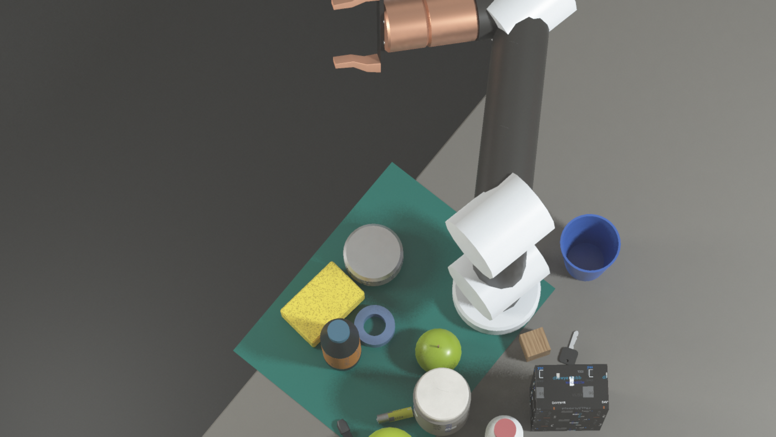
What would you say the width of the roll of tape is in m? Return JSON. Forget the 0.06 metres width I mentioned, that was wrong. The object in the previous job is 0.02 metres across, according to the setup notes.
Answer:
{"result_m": 0.05}
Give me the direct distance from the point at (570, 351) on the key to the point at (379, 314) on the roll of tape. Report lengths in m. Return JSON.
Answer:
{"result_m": 0.27}
